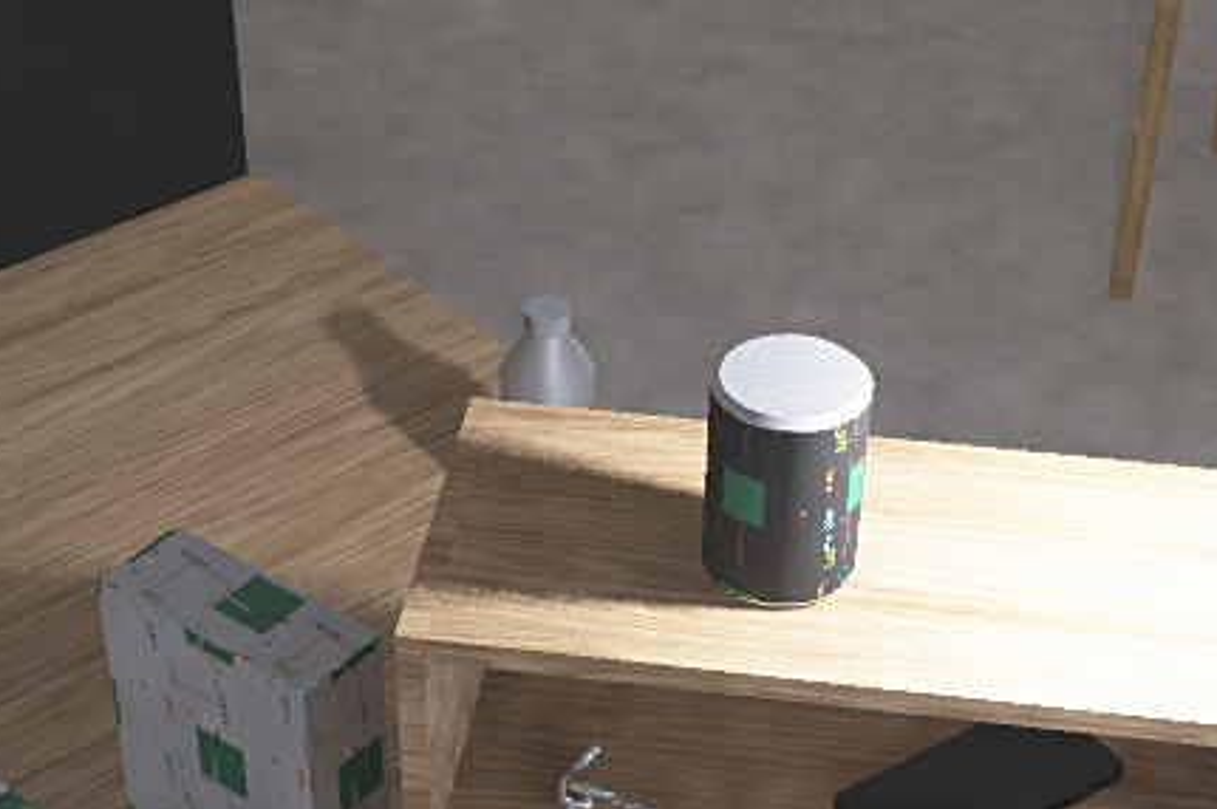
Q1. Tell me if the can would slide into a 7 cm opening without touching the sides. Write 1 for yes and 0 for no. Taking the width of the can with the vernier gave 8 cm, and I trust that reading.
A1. 0

